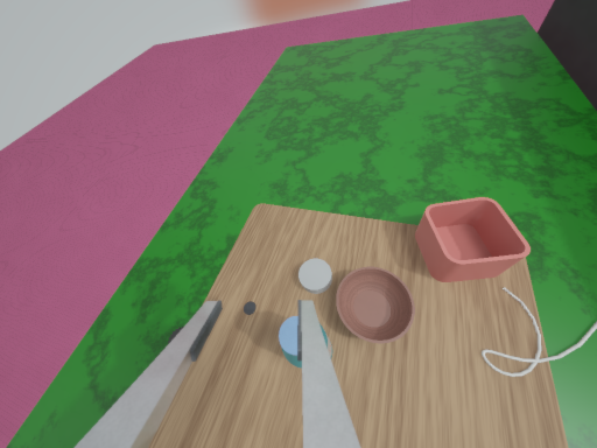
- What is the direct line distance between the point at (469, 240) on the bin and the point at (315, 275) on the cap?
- roughly 0.236 m
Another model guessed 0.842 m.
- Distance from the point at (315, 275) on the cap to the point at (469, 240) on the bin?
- 0.236 m
